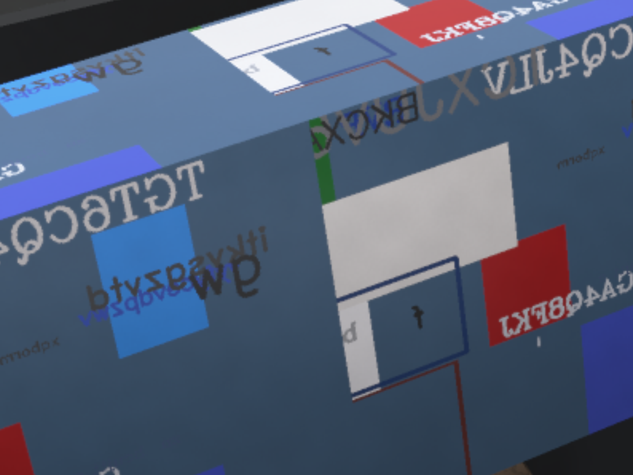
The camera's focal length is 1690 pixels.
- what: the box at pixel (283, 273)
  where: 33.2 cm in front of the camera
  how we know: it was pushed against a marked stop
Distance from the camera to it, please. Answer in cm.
33.2
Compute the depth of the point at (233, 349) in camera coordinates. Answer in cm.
33.4
